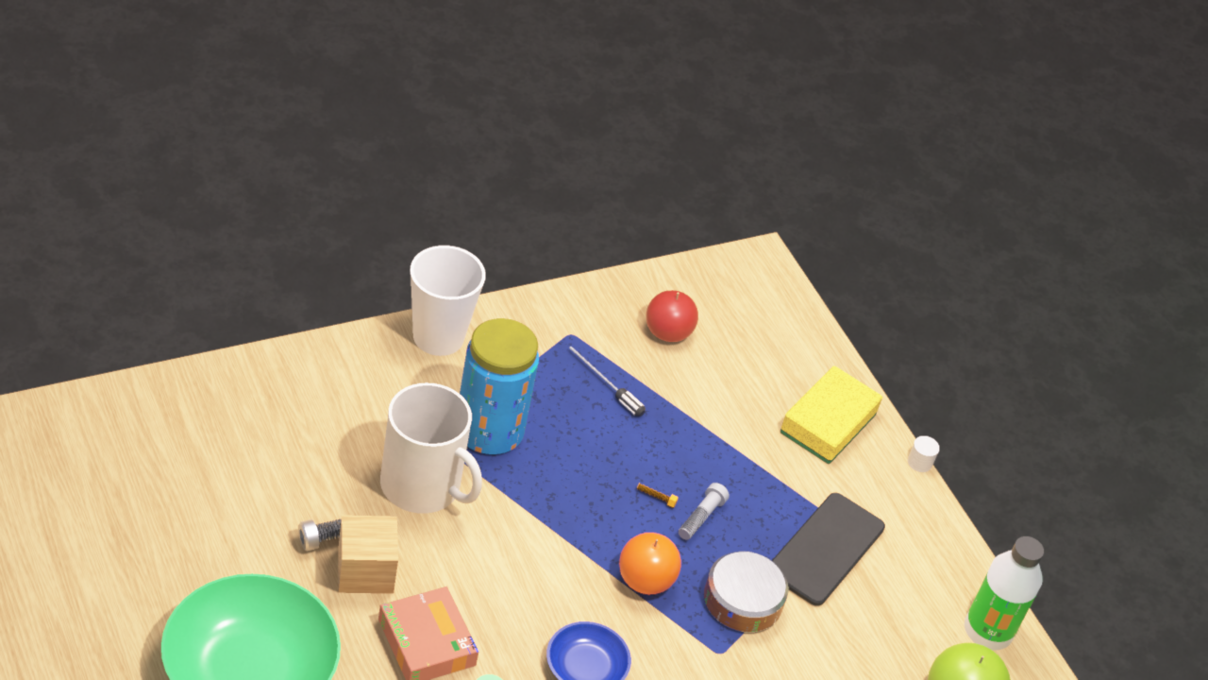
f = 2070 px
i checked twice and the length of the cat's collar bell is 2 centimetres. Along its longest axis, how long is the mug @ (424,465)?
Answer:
14 centimetres
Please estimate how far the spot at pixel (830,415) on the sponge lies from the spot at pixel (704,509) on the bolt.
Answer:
21 centimetres
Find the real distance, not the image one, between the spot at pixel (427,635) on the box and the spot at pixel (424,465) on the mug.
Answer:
18 centimetres
